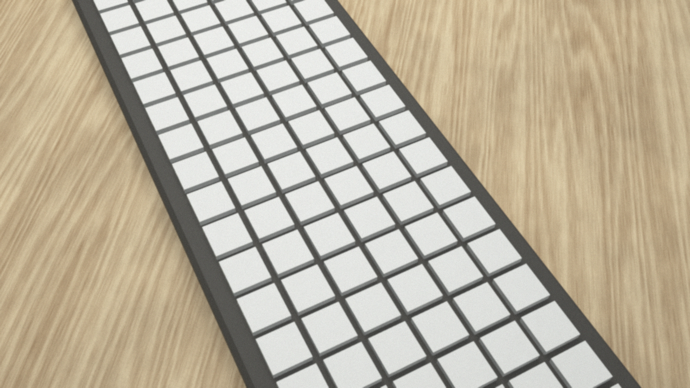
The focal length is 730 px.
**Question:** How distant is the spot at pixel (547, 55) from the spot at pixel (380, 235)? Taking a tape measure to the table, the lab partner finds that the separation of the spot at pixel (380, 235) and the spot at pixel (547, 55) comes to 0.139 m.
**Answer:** Straight line: 0.139 m.

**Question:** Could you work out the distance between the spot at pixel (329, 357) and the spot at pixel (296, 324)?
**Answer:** 0.016 m

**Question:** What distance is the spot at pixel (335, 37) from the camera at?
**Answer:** The camera is 0.328 m from the spot at pixel (335, 37).

